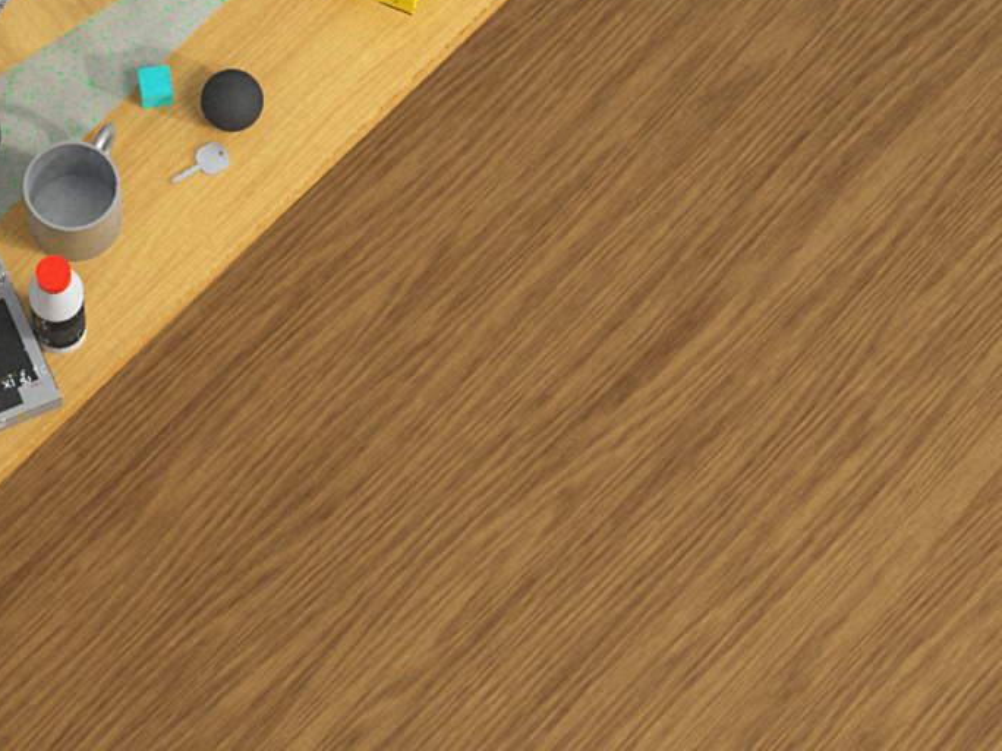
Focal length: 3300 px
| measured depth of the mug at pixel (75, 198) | 2.93 metres. |
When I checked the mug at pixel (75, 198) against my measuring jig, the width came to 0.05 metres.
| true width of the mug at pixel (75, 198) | 0.05 metres. |
